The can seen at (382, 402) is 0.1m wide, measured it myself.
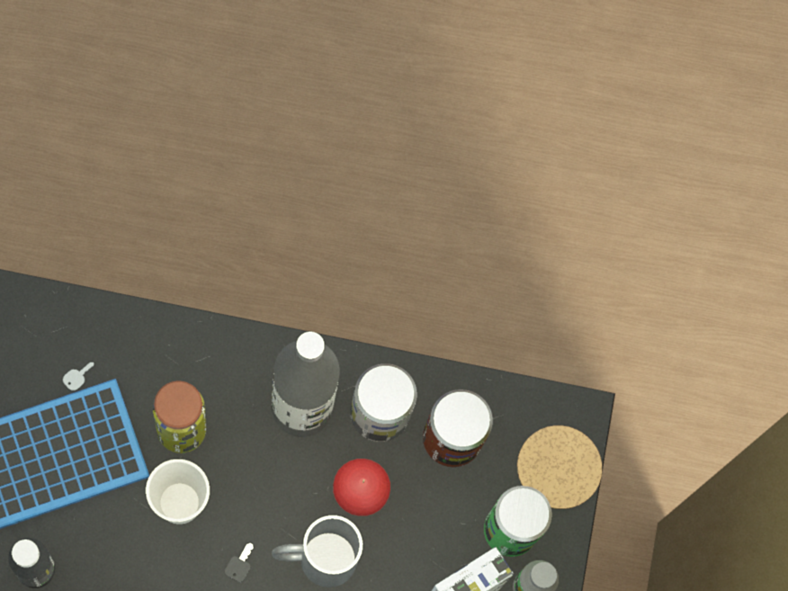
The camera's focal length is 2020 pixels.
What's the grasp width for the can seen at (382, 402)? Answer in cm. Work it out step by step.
Real size ≈ 10.0 cm (your figure)
There's nothing to calculate: the width is 10.0 cm.
